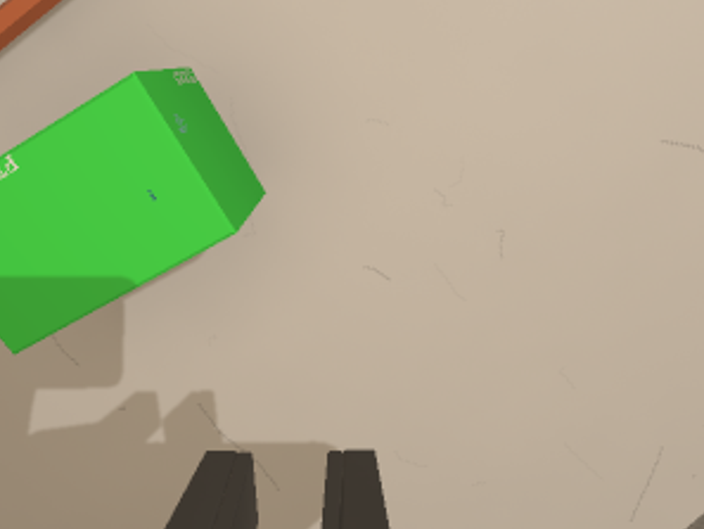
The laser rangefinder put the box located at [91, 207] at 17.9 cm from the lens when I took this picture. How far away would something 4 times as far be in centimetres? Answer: 71.6 cm
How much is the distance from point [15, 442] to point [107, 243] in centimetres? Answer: roughly 14.6 cm
